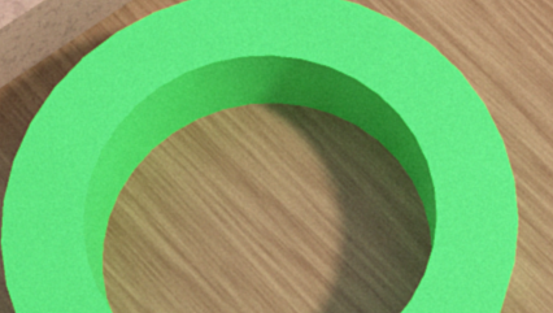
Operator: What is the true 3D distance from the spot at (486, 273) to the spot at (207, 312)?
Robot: Approx. 6.6 cm
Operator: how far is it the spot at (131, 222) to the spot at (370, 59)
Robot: Approx. 6.8 cm
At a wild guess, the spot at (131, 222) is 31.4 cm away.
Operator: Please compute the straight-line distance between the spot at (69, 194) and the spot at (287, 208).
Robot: Approx. 5.2 cm
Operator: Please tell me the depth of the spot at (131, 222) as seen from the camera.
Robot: Approx. 33.2 cm
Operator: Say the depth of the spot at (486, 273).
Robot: Approx. 29.6 cm
